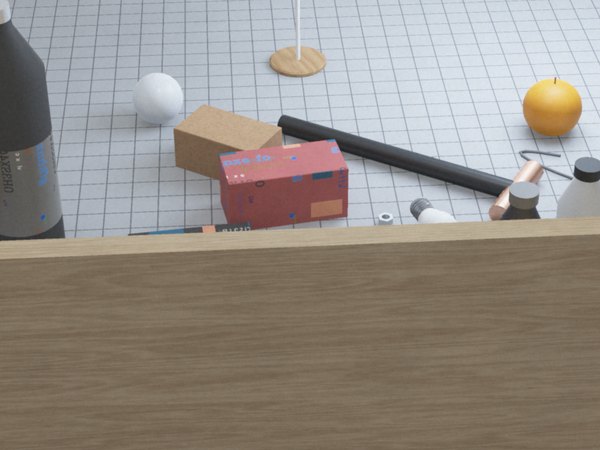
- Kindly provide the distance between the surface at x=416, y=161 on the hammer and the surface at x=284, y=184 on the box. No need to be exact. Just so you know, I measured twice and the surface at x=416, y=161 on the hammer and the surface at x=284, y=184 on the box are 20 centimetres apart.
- 20 centimetres
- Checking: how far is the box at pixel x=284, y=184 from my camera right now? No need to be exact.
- 174 centimetres
